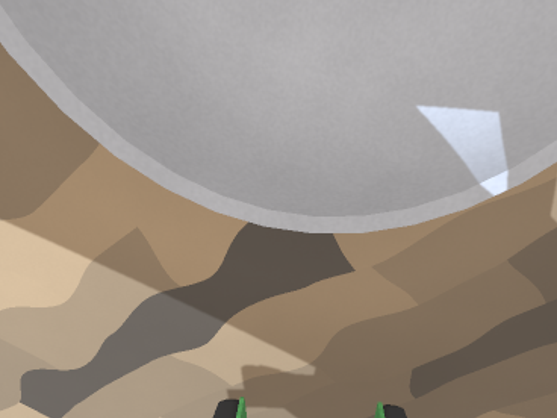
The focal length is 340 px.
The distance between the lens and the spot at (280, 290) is 3.8 inches.
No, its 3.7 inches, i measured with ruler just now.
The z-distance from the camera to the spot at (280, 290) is 3.7 inches.
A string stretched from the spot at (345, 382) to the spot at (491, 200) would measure 2.9 inches.
